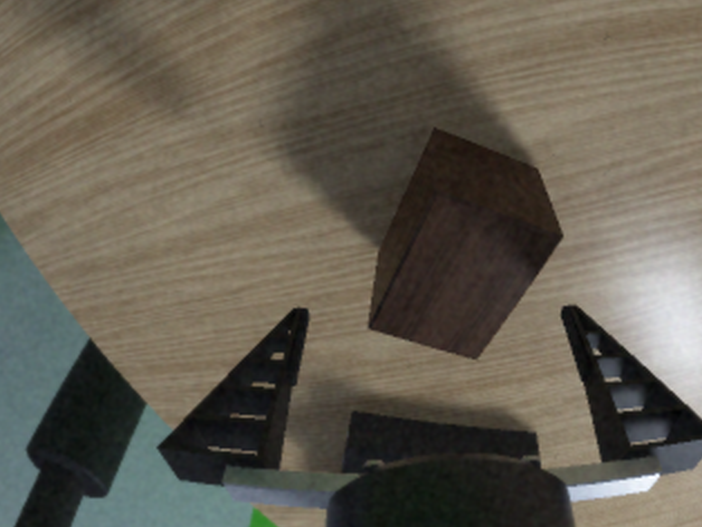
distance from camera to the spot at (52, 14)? 0.165 m
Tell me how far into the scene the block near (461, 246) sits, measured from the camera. 0.151 m
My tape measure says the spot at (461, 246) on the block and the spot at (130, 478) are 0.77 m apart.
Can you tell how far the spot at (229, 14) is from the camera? 0.168 m
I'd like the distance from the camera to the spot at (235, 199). 0.219 m
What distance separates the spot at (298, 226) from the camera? 0.223 m
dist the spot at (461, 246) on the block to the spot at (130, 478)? 0.77 m
